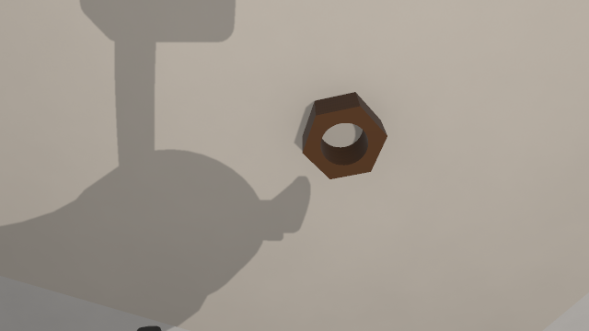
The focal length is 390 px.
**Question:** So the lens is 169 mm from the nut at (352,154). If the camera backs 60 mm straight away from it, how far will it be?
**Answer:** 229 mm

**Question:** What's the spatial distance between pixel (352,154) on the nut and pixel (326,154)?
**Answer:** about 12 mm

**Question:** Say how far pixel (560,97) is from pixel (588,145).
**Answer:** about 30 mm

